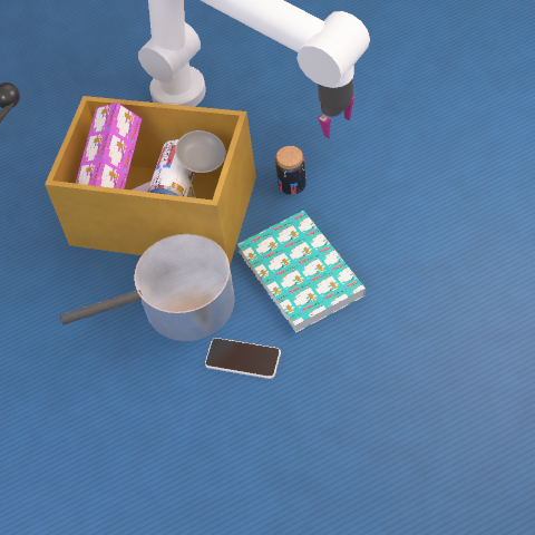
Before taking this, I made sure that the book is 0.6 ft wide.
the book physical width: 0.6 ft.
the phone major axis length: 0.5 ft.
